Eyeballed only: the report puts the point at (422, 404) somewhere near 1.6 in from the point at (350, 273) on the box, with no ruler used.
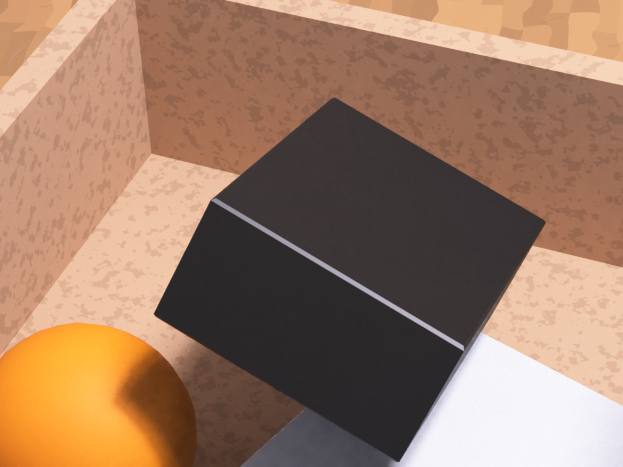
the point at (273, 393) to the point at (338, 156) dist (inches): 3.8
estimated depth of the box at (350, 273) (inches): 19.3
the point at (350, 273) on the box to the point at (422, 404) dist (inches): 1.4
